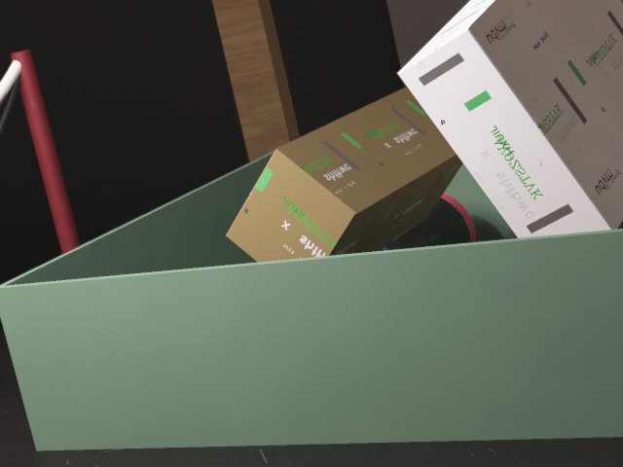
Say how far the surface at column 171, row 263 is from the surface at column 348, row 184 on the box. 11.6 inches
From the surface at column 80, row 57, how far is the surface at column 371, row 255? 155.3 inches
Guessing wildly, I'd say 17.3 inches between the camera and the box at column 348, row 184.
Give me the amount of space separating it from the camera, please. 40.6 inches
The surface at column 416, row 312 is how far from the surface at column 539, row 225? 4.6 inches
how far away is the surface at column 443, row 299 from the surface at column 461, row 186 16.8 inches
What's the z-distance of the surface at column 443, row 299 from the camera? 37.4 inches
